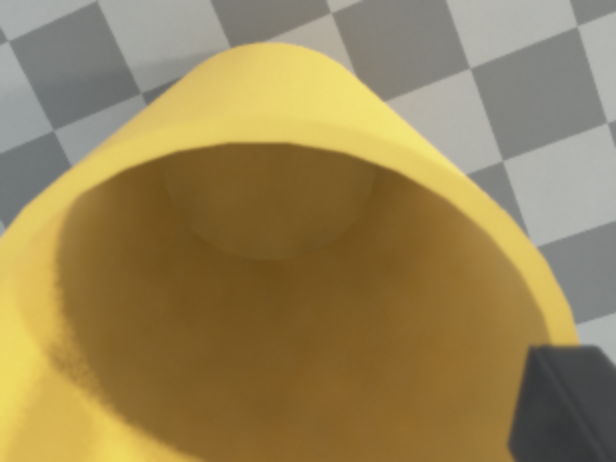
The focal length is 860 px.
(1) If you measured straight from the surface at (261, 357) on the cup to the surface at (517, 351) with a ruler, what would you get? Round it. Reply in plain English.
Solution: It comes to 7 centimetres.
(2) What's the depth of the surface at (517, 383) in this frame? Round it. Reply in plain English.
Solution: 13 centimetres, roughly.
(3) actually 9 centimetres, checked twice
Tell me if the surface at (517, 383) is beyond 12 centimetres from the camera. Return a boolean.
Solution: false
